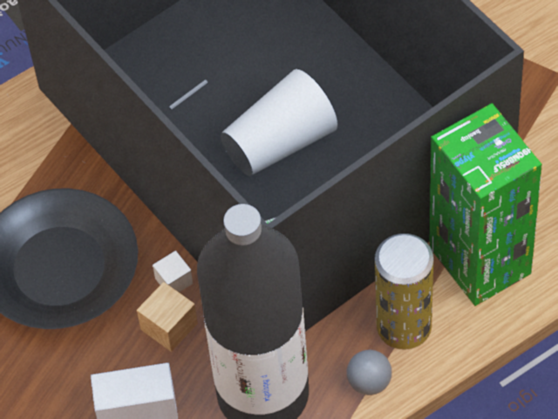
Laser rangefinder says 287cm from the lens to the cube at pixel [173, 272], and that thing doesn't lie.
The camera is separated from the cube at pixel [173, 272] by 287cm.
